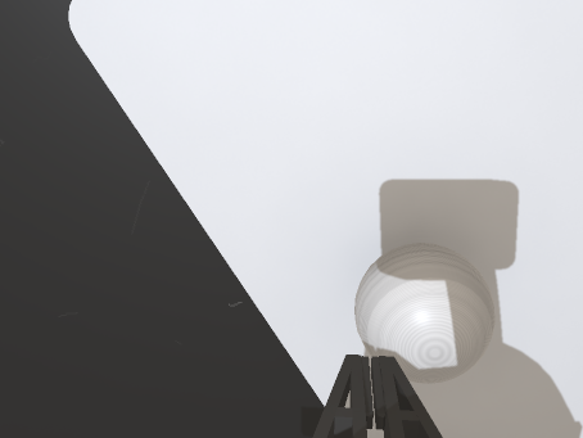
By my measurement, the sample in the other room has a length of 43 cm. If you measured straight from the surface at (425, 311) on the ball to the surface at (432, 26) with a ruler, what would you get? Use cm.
7.8 cm
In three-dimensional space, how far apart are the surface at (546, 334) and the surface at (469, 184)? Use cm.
6.2 cm
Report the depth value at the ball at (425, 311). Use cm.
11.7 cm
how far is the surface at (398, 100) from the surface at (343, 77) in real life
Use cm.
1.8 cm
